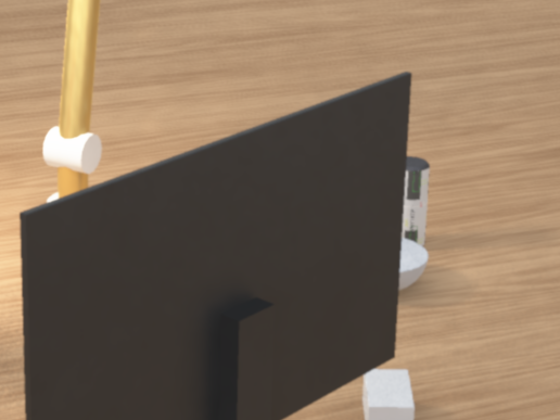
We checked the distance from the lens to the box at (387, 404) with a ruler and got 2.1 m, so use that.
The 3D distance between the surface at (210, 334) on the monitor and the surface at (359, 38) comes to 1.9 m.
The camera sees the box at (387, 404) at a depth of 2.1 m.
